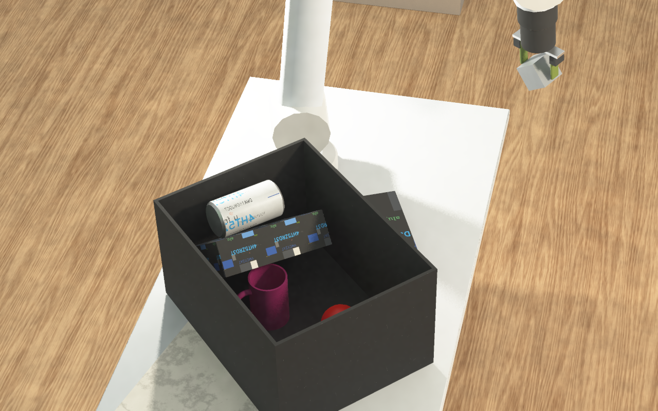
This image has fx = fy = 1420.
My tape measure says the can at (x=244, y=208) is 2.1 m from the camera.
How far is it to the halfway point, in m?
1.05 m
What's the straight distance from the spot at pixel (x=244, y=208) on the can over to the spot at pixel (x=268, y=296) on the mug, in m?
0.13 m
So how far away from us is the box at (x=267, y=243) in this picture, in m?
2.09 m
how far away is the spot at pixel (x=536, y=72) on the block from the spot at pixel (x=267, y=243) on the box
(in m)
0.56 m
